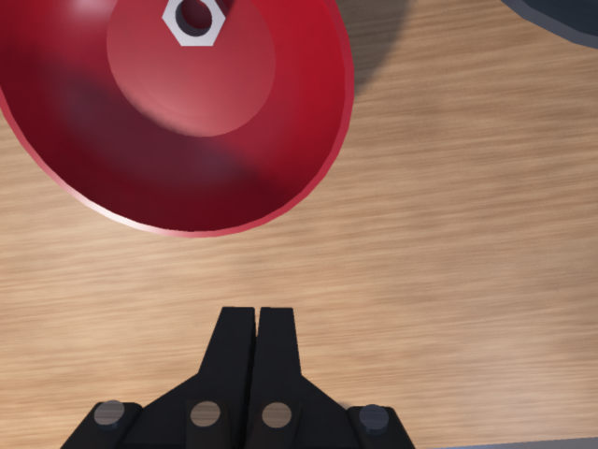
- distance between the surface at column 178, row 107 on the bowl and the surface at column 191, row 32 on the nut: 33 mm.
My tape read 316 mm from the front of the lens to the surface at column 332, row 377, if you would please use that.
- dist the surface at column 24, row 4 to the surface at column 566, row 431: 383 mm.
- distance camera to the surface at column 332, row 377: 316 mm.
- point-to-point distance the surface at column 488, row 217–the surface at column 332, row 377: 138 mm.
